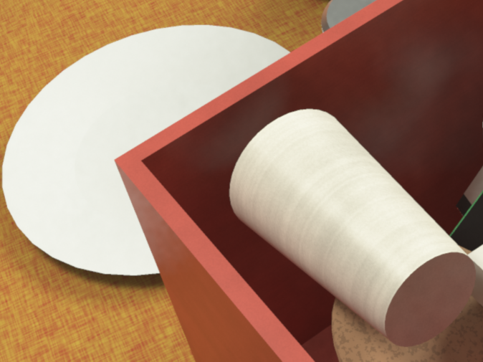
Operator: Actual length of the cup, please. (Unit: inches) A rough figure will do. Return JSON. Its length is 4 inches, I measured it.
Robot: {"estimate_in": 4}
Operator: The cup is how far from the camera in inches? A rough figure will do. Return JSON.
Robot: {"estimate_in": 15}
